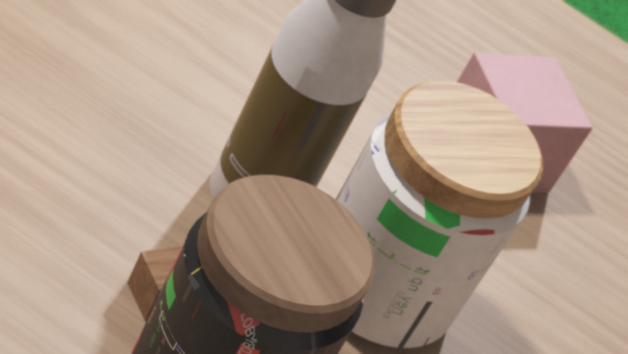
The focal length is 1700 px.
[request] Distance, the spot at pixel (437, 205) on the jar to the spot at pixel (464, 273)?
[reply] 3.9 centimeters
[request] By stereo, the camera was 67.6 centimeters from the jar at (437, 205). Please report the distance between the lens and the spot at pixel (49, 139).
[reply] 74.6 centimeters
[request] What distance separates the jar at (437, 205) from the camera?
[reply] 67.6 centimeters
